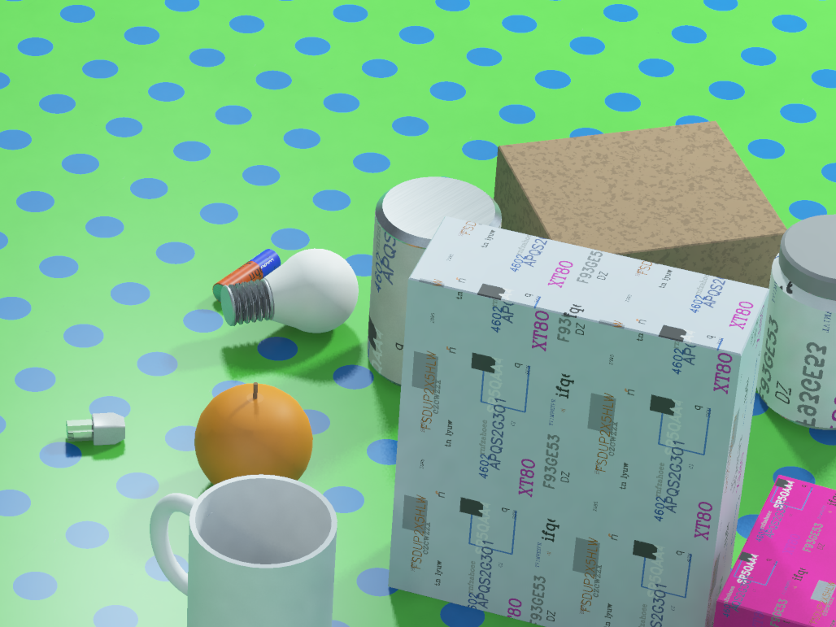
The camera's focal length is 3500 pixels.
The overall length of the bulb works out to 0.08 meters.
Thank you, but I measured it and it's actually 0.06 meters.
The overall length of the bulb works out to 0.06 meters.
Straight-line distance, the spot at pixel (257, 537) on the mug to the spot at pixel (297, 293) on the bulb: 0.18 meters.
